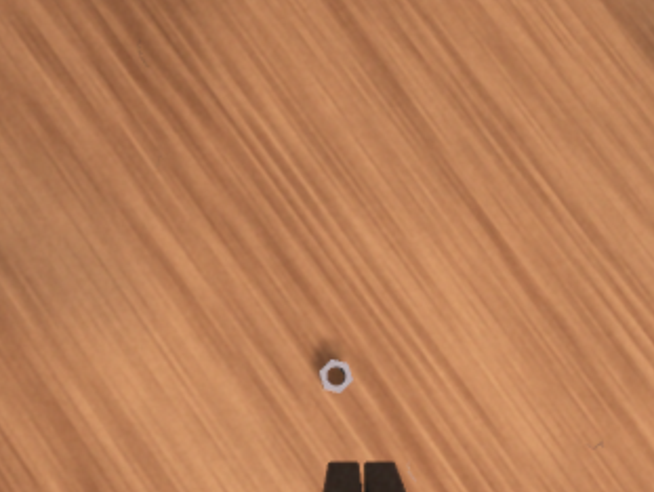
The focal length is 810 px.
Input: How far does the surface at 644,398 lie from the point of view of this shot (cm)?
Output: 27.5
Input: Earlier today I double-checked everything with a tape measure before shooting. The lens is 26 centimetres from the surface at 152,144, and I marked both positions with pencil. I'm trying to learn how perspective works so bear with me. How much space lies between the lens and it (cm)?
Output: 26
